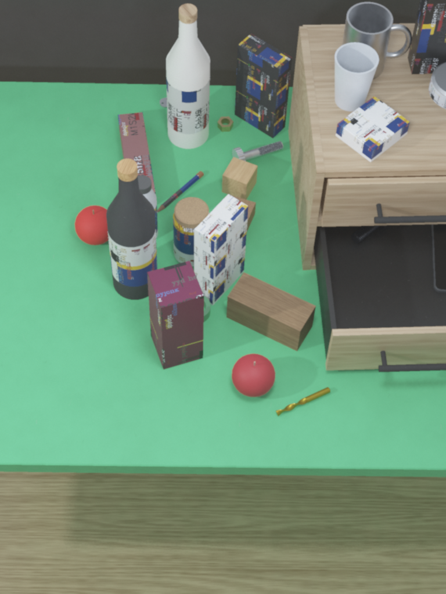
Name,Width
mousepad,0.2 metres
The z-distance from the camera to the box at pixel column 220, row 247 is 1.8 metres.
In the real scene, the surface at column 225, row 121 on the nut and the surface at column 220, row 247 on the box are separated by 0.4 metres, point to point.
